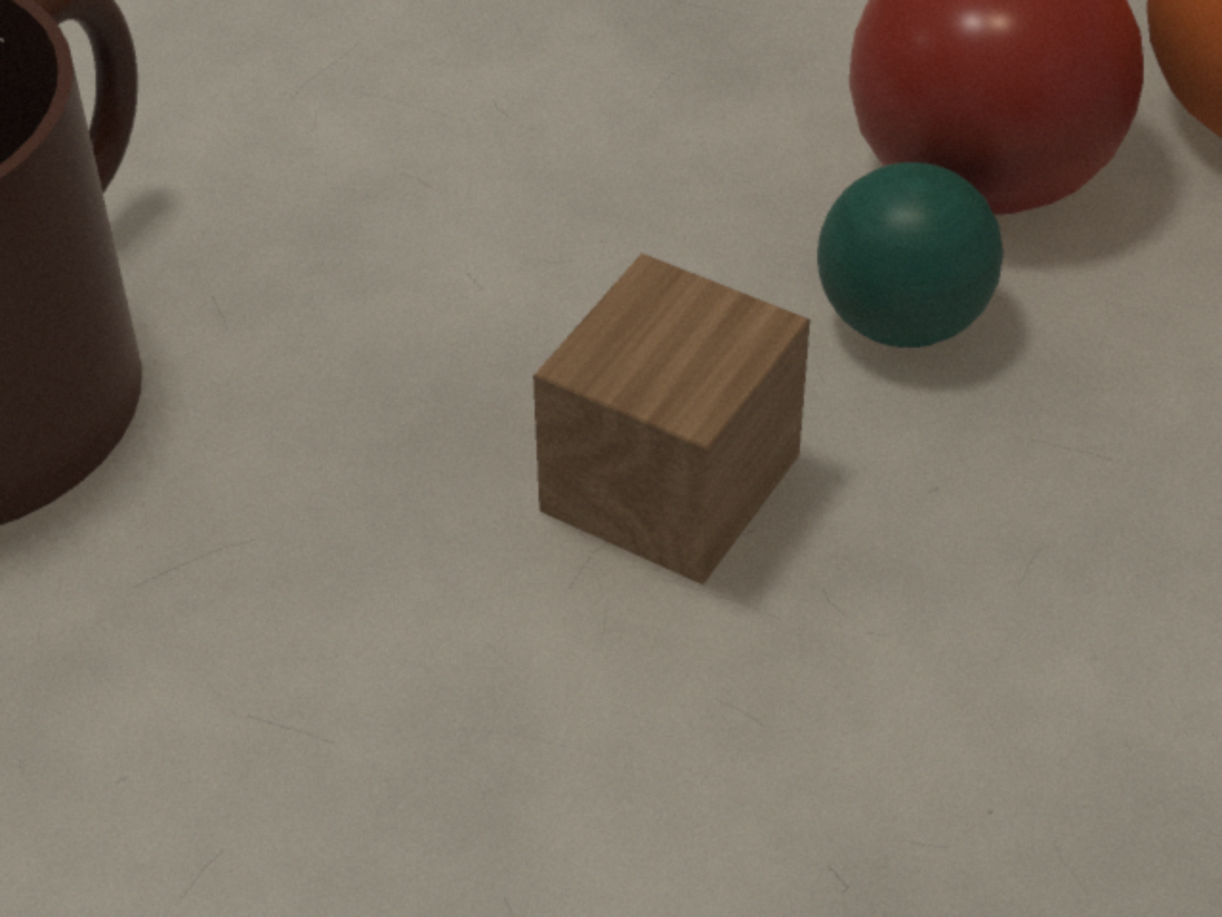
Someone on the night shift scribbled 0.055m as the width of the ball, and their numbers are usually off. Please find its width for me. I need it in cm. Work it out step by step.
Depth ≈ 50.3 cm
Opposite edges: (818, 255), (1003, 255)
Size in pixels = 1003 - 818 = 185 px
Focal length ≈ 2210 px
Actual size = depth * size in pixels / focal length = 50.3 * 185 / 2210 = 4.2 cm
